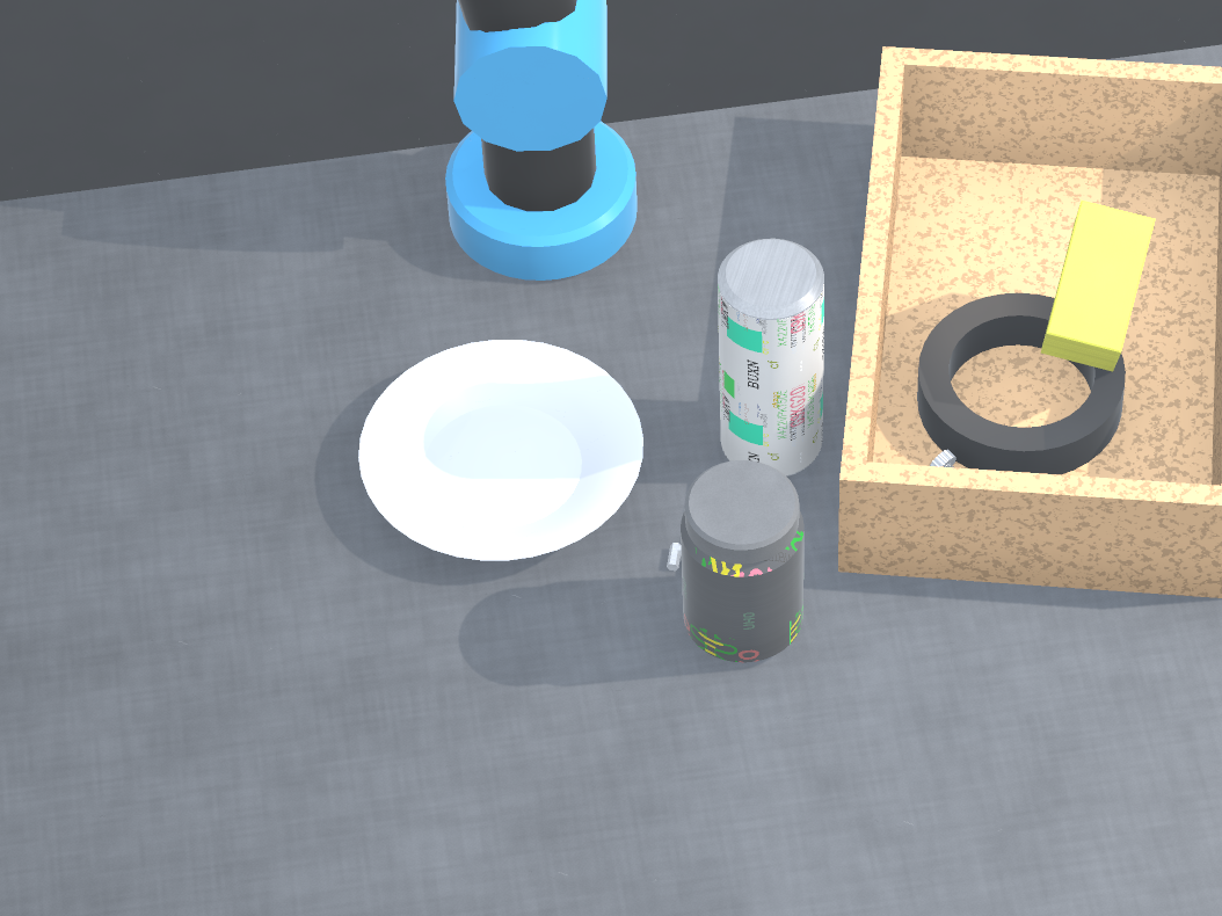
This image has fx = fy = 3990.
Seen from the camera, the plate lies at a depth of 2.07 m.
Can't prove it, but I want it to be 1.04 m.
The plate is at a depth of 2.07 m.
